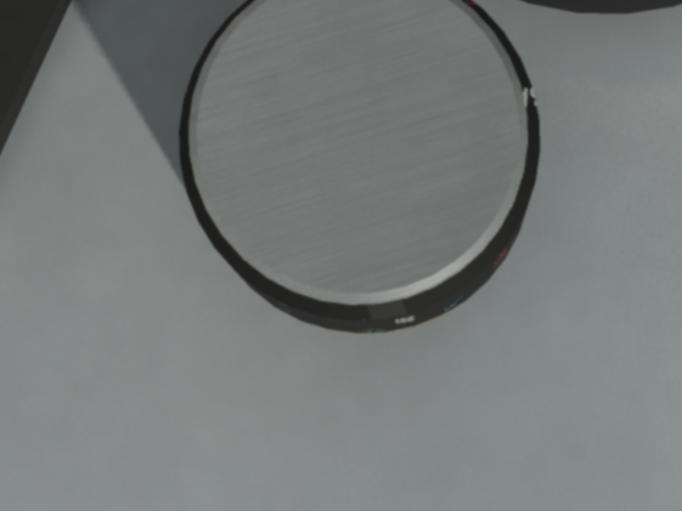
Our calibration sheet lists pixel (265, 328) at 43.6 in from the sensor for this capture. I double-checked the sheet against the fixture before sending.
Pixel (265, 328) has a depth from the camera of 43.6 in.
